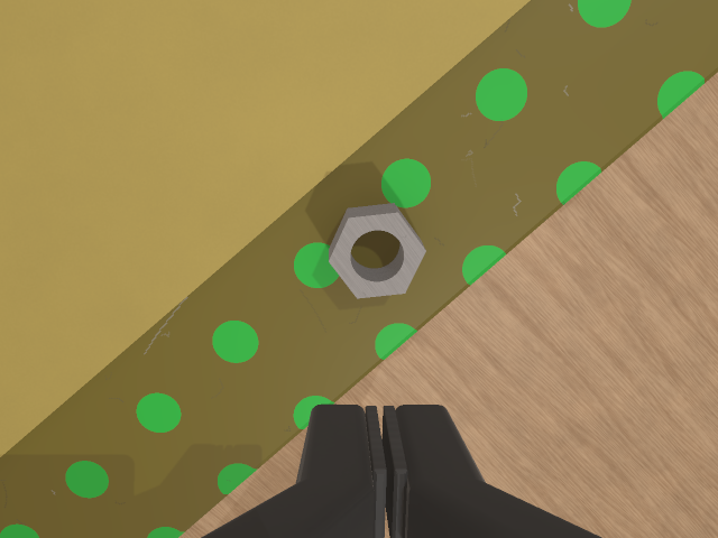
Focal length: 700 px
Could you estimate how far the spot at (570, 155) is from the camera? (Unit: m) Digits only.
0.22
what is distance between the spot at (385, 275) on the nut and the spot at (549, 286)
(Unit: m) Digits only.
0.938
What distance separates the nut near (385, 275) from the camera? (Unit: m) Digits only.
0.22
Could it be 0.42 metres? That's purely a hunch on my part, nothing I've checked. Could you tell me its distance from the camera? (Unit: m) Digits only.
0.22
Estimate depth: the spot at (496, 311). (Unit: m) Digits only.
1.121
